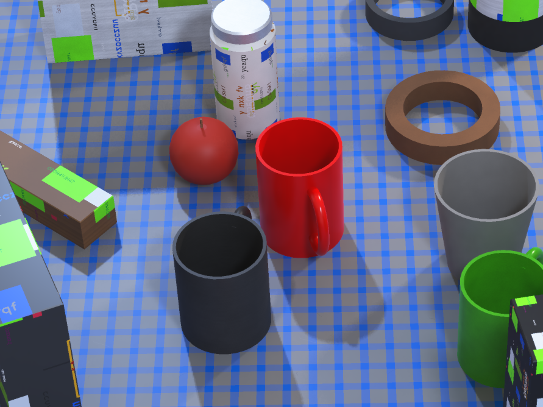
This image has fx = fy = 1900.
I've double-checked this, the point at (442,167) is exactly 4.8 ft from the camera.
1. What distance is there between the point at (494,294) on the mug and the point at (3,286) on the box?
Approx. 1.2 ft.
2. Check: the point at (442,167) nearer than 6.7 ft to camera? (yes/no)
Yes.
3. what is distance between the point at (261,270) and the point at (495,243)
Approx. 0.6 ft.
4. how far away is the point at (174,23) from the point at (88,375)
Approx. 1.2 ft.
